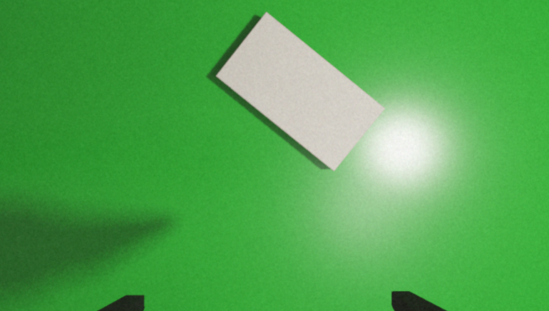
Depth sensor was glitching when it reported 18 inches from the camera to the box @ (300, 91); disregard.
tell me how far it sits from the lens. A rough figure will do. 16 inches
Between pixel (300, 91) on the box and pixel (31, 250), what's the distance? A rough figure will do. 13 inches
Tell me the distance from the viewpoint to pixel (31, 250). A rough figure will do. 18 inches
